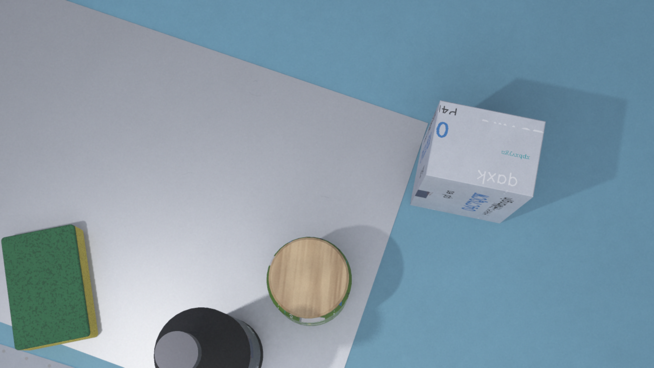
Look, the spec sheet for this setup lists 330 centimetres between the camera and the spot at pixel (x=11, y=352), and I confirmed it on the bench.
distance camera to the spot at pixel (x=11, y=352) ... 330 centimetres
